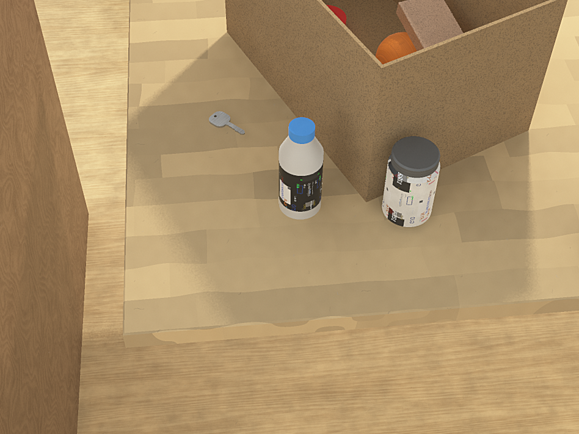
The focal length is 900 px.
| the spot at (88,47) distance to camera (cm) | 248 |
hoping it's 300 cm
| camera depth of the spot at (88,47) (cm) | 248 |
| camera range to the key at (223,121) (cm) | 121 |
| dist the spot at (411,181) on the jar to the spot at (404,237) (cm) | 8.8 |
